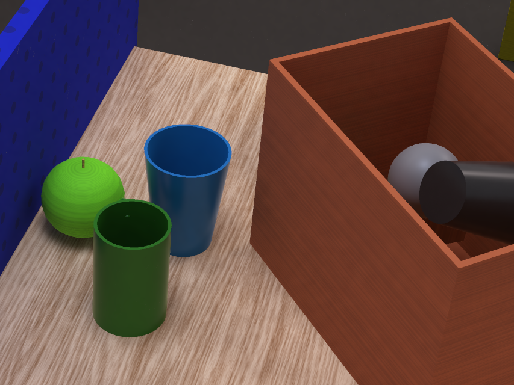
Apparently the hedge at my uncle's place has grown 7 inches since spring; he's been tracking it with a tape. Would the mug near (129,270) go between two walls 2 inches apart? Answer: No
